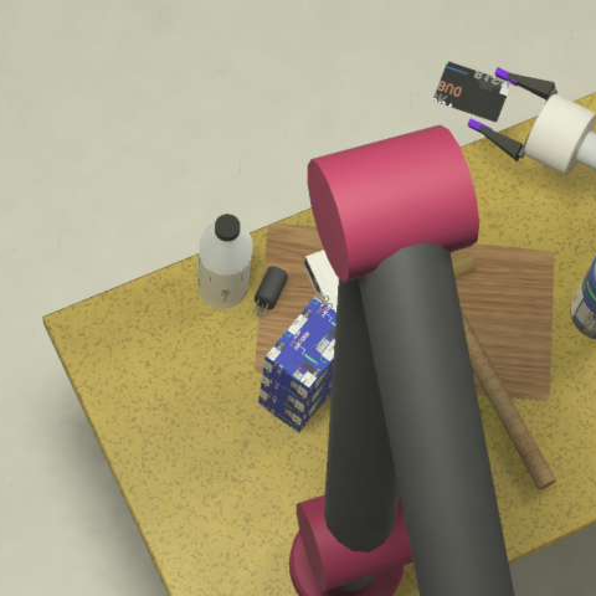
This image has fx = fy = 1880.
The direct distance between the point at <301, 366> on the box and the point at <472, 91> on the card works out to 1.4 feet.
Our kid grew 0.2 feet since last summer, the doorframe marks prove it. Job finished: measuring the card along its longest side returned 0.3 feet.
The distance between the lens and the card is 8.3 feet.
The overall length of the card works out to 0.3 feet.
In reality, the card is 0.2 feet wide.
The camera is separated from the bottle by 7.9 feet.
